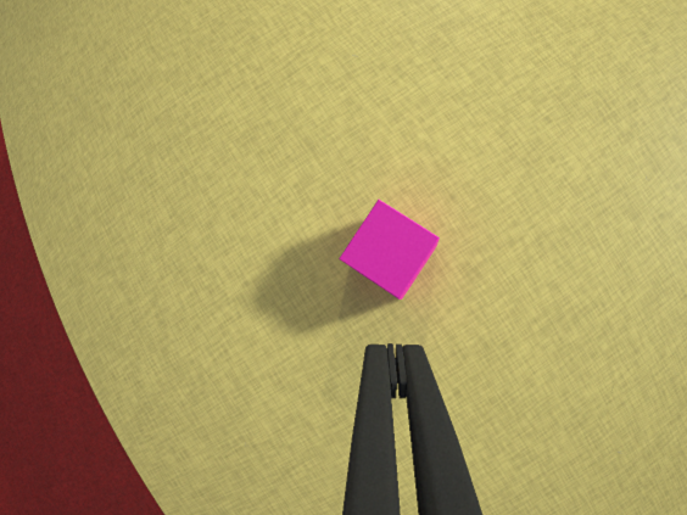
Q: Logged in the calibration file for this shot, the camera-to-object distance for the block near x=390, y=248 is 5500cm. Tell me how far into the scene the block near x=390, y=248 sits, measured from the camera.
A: About 22.6cm, going by the photo. Is 5500cm a typo?
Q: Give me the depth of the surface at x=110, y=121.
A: Around 31.1cm.
